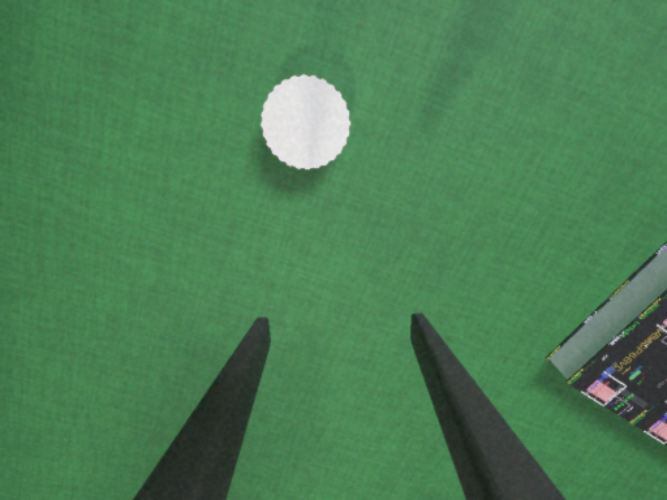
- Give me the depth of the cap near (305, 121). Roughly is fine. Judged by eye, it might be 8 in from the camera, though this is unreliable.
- Roughly 7 in
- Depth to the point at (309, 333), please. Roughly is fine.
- Roughly 10 in
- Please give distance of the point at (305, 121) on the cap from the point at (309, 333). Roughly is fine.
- Roughly 6 in
